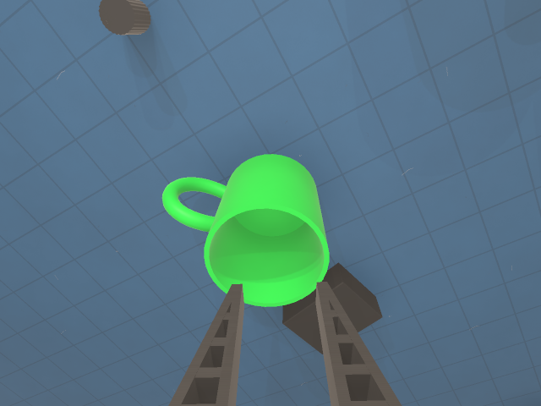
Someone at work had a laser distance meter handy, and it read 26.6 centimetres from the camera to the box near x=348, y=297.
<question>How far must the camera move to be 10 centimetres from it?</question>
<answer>16.6 centimetres</answer>
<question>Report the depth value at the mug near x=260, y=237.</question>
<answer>Around 26.6 centimetres</answer>
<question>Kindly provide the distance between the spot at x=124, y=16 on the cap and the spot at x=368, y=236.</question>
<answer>Around 21.9 centimetres</answer>
